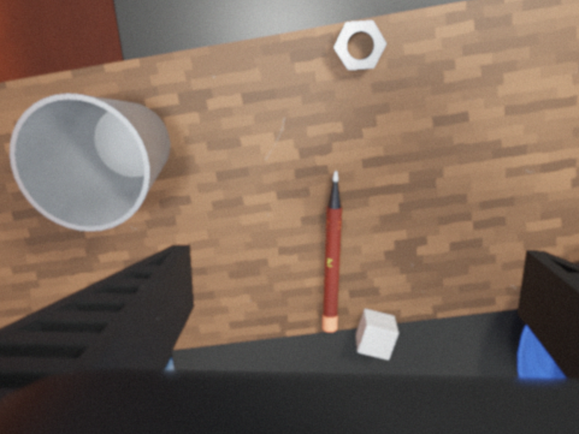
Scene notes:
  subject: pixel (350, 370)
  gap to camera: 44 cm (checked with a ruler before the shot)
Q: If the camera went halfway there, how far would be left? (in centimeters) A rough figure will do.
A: 22
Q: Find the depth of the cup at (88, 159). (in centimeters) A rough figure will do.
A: 37
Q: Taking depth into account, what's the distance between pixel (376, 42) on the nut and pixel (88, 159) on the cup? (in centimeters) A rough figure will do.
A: 24
